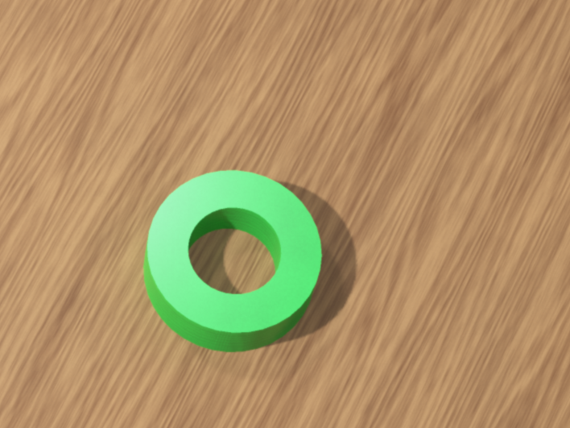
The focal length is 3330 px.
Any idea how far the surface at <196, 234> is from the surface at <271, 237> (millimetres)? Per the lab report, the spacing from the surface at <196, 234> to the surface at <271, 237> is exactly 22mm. 22mm
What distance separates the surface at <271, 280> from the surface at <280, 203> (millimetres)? 24mm
